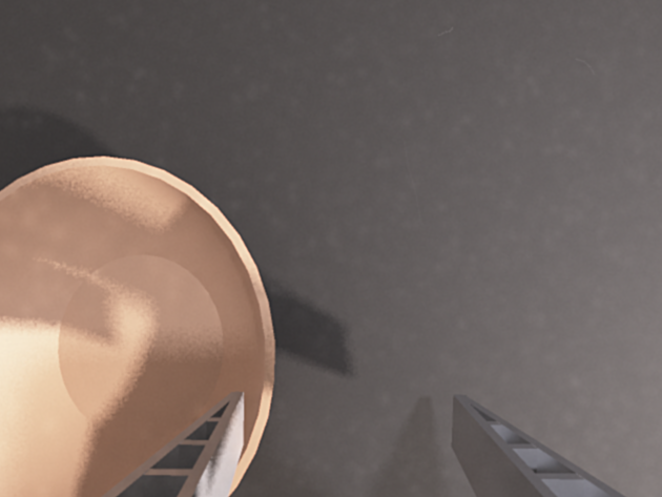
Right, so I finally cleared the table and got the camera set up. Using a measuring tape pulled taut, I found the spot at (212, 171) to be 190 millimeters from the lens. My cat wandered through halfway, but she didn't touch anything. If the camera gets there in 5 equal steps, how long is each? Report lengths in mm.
38 millimeters
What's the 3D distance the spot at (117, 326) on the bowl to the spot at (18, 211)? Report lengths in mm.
48 millimeters
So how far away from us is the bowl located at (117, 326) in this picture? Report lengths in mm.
189 millimeters
